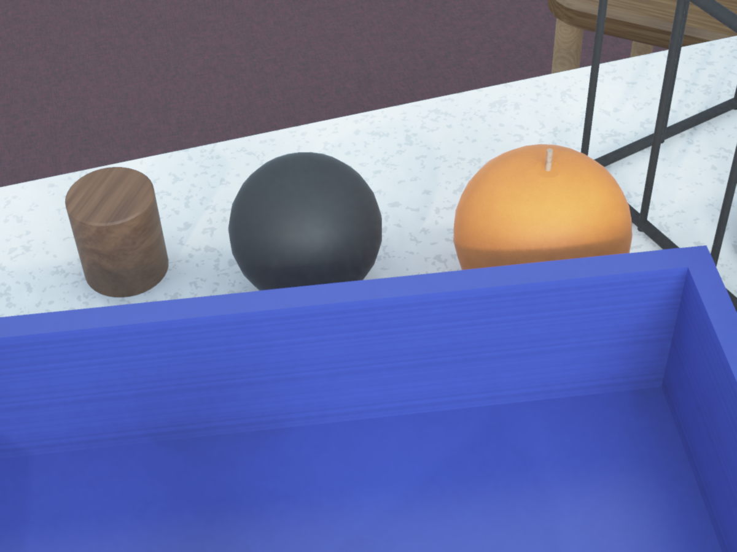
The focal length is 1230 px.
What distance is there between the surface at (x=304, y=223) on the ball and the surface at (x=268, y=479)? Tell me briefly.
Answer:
~10.7 centimetres
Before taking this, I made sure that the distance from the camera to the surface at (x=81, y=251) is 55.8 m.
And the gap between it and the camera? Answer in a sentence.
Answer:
About 55.8 centimetres, going by the photo. Is 55.8 m a typo?
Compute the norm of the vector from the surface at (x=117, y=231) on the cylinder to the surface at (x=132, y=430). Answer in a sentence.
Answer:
It comes to 9.3 centimetres.
